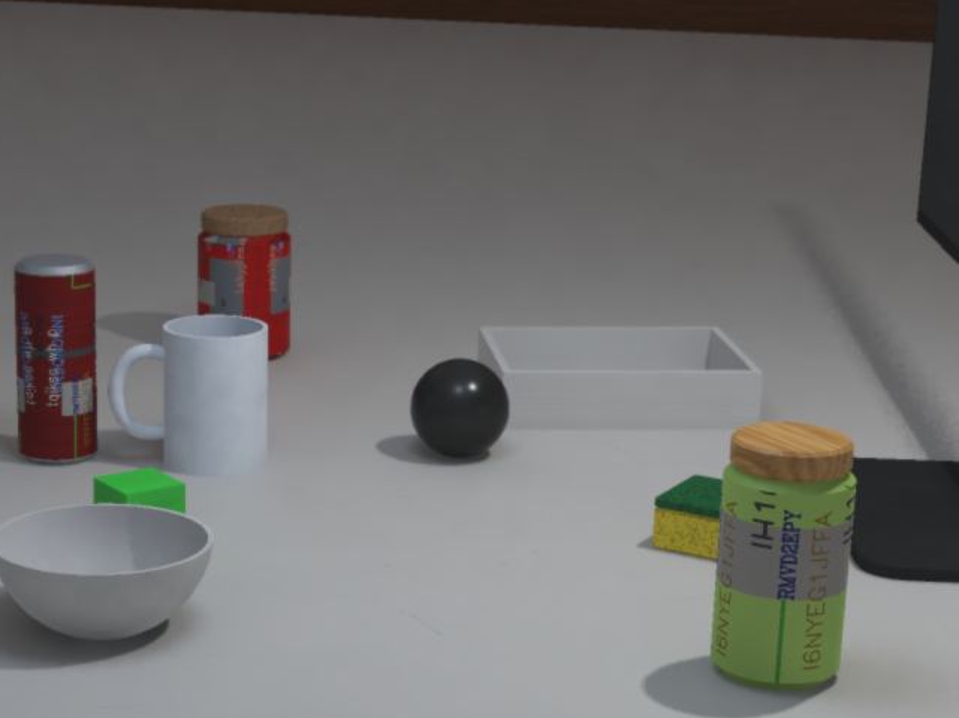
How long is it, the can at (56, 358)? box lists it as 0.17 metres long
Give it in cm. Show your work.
Real size ≈ 17.0 cm (as stated)
Answer: 17.0 cm
